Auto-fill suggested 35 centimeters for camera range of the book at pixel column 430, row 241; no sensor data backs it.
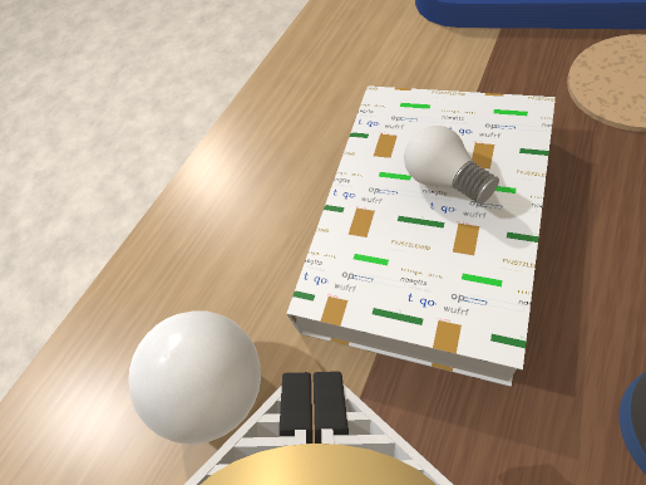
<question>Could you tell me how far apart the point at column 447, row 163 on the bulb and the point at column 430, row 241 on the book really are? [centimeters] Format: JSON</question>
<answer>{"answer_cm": 4.2}</answer>
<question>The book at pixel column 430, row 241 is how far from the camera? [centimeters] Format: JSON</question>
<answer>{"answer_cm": 25.6}</answer>
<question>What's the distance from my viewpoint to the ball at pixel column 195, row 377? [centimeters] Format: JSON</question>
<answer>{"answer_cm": 20.9}</answer>
